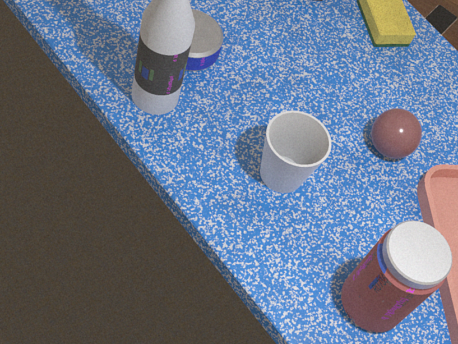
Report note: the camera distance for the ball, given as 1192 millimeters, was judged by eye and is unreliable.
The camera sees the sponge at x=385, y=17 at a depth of 1073 millimeters.
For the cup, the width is 76 millimeters.
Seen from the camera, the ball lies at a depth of 926 millimeters.
